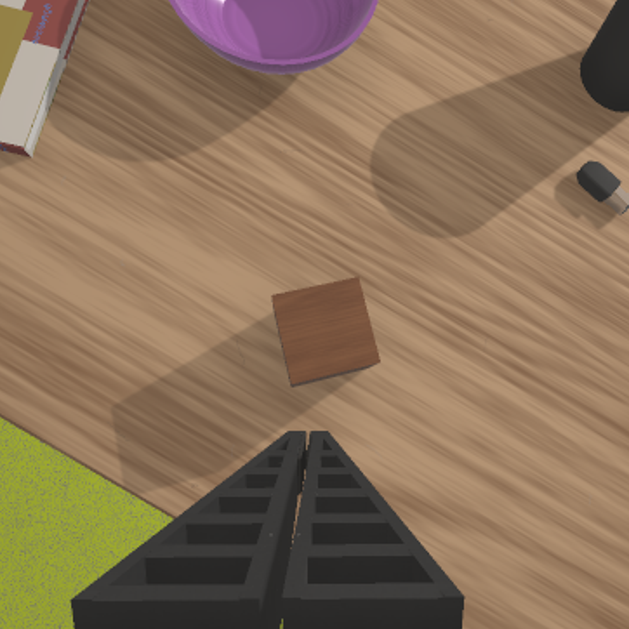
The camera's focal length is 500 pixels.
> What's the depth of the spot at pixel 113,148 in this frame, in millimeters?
305 mm.
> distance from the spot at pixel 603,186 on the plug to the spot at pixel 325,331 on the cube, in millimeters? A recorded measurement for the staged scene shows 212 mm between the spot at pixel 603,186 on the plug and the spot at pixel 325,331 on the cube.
212 mm.
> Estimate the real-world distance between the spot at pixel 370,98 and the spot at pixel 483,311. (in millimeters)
157 mm.
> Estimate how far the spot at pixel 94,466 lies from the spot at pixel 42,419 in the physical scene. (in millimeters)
36 mm.
